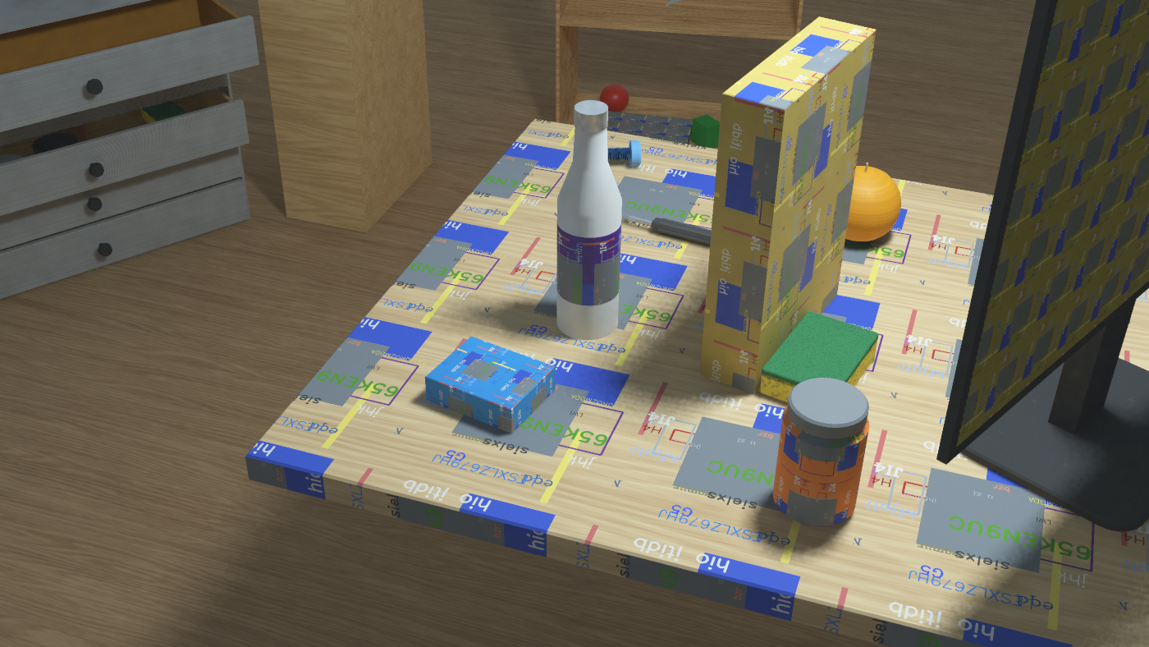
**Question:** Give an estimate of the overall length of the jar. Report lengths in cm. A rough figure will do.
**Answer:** 12

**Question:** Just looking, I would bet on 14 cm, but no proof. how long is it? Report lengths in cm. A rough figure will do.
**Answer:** 12

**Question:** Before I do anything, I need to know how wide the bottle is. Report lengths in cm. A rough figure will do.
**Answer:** 6

